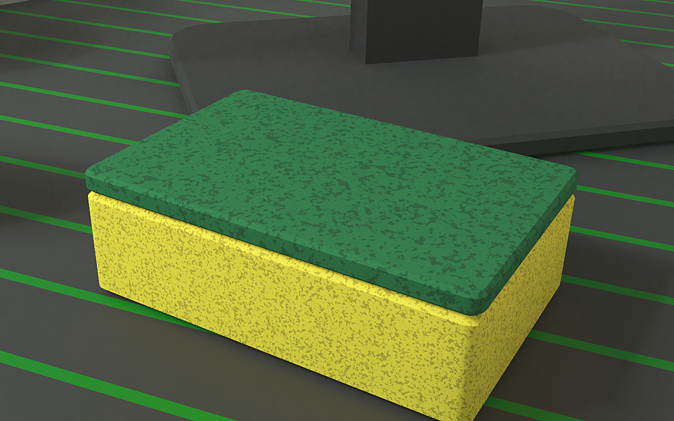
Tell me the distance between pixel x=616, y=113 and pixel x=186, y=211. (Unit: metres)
0.204
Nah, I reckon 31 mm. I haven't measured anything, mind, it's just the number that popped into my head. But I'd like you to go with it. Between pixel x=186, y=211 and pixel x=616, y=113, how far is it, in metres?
0.204
